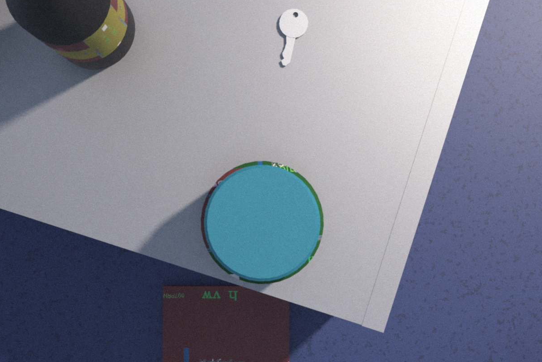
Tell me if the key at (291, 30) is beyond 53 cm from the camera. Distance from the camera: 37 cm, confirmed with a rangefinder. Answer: No
